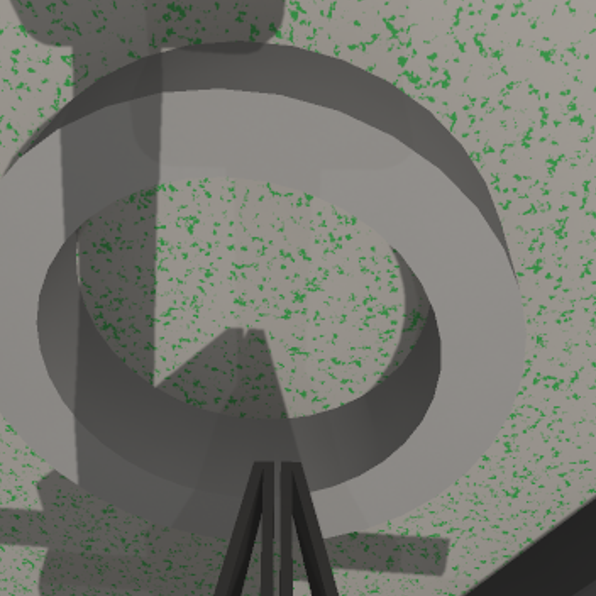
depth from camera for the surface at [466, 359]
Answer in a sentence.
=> The range from the camera to the surface at [466, 359] is 0.144 meters.
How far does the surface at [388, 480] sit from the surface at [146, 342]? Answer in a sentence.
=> Measured point to point, the surface at [146, 342] and the surface at [388, 480] are 0.061 meters apart.
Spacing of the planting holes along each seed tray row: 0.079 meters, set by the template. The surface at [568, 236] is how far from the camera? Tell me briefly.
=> The surface at [568, 236] sits 0.155 meters from the camera.
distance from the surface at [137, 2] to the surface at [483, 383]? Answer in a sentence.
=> A straight line from the surface at [137, 2] to the surface at [483, 383] would be 0.092 meters long.
